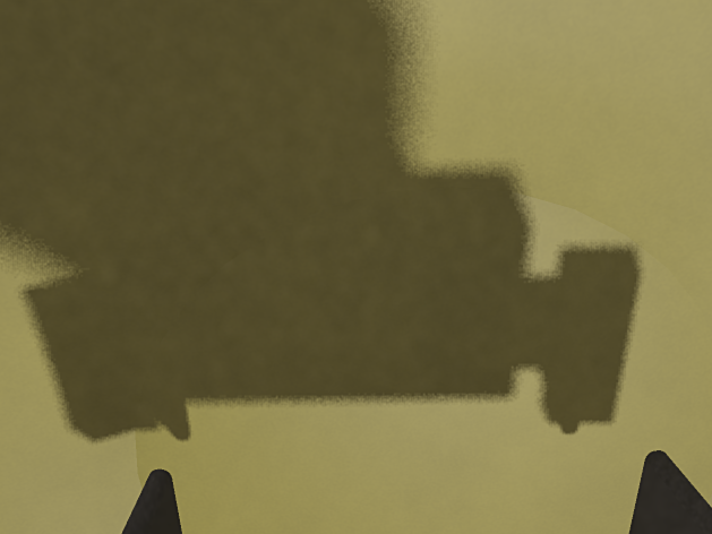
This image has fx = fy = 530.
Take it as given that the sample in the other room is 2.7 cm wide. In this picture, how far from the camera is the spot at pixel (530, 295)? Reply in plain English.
The camera is 10.7 cm from the spot at pixel (530, 295).
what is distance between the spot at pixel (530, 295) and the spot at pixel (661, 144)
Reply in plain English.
Around 3.6 cm, point to point.
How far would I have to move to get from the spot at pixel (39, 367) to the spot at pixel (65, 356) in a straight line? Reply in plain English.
Roughly 0.5 cm in a straight line.
